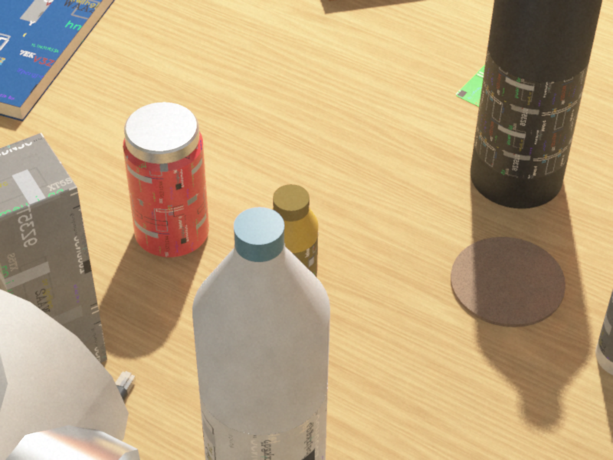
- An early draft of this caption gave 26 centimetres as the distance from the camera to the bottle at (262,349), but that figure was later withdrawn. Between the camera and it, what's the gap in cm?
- 80 centimetres
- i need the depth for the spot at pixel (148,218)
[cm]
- 113 centimetres
